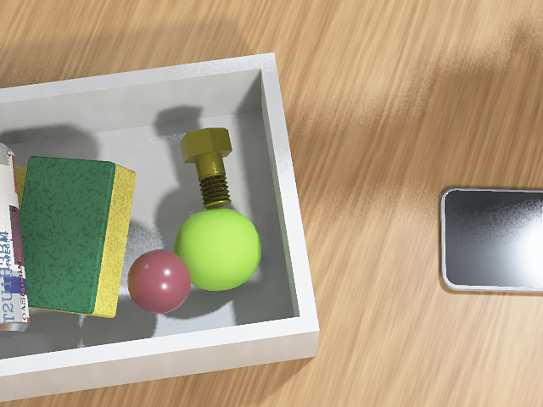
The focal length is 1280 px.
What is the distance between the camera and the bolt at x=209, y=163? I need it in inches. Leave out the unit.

34.2

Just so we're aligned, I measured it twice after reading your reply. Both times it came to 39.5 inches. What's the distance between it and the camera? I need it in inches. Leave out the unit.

39.5

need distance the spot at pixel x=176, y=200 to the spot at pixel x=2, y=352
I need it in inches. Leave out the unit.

7.4

